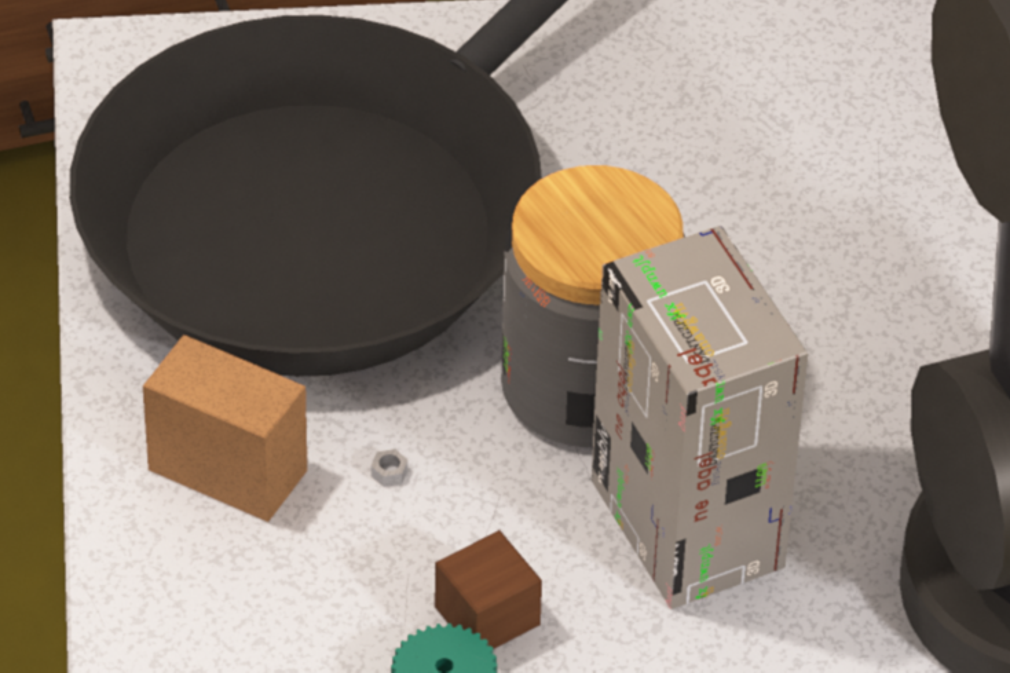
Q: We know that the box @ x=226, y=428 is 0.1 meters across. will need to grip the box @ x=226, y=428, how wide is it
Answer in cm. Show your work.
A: True size = 10.0 cm (your figure)
There's nothing to calculate: the width is 10.0 cm.
